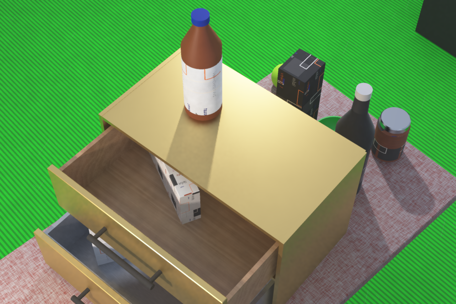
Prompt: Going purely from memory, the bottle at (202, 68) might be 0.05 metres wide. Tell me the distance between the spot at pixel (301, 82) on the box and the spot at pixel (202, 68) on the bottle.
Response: About 0.32 metres.

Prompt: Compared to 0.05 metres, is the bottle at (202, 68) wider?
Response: Yes.

